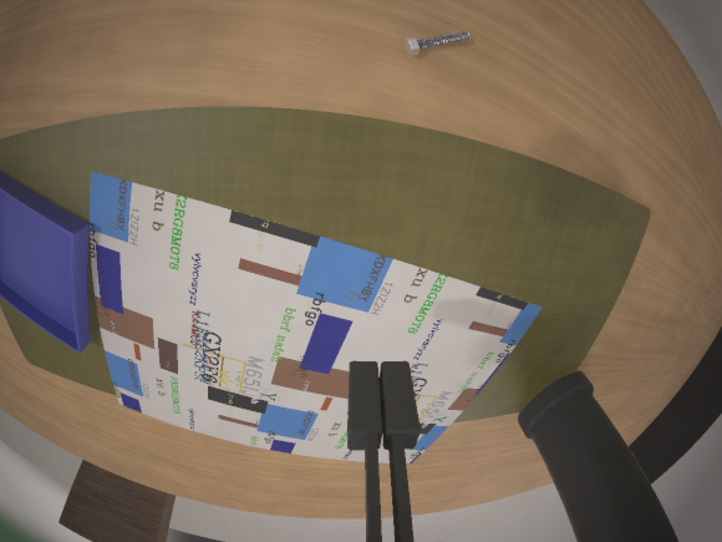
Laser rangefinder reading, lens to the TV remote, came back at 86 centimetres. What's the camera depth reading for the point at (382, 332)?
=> ~17.8 centimetres.
